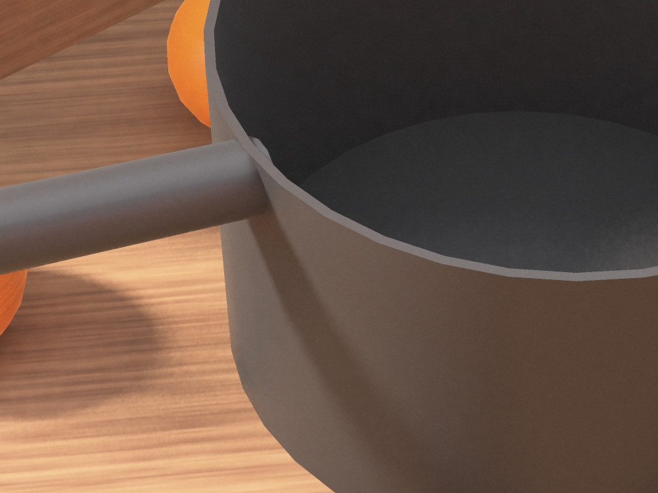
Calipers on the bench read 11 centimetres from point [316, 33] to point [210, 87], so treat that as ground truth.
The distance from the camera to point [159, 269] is 76.7 centimetres.
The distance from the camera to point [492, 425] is 64 centimetres.
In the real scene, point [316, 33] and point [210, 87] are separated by 11 centimetres, point to point.
